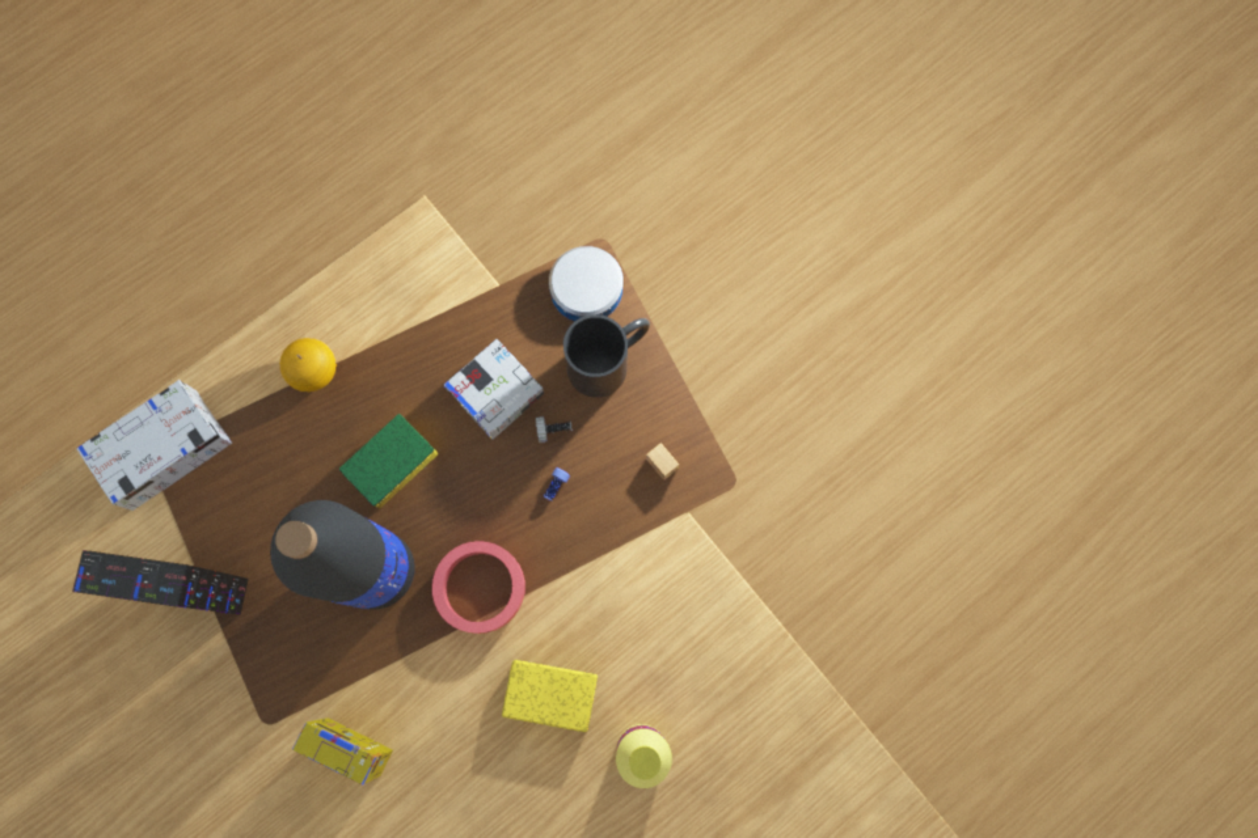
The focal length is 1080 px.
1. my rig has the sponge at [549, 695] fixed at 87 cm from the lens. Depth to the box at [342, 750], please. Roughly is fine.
81 cm
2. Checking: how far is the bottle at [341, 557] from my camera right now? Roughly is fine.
72 cm
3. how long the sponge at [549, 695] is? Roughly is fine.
7 cm
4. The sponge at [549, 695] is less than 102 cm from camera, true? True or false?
true
